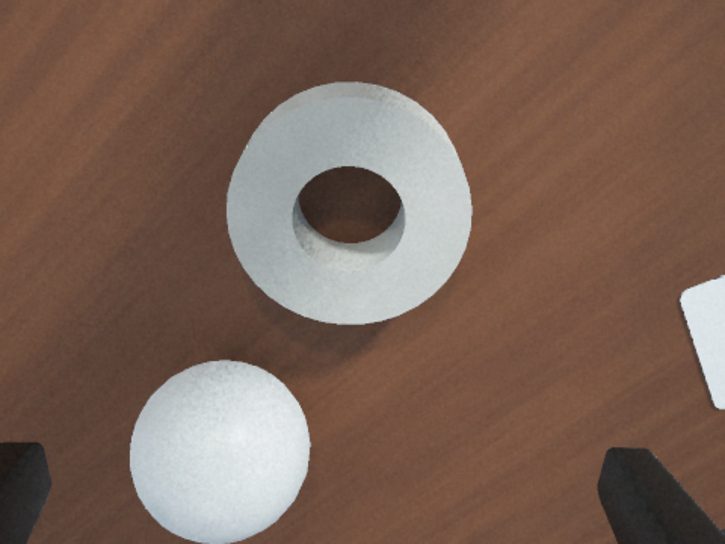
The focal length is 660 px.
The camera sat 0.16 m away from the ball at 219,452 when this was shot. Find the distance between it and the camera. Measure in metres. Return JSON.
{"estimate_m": 0.16}
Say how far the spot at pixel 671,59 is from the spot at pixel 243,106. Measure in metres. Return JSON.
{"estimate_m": 0.104}
